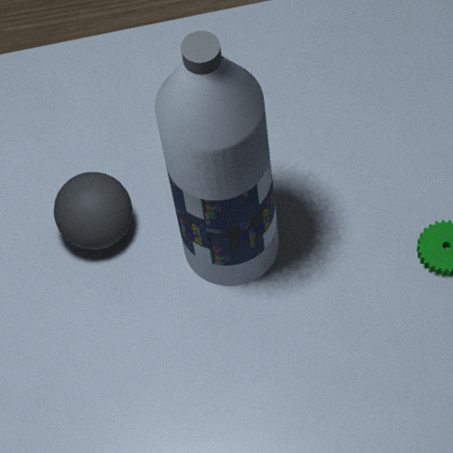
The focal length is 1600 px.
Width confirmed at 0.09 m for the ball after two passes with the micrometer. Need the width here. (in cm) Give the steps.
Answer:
Actual span ≈ 9.0 cm (from the question)
So the width is 9.0 cm.
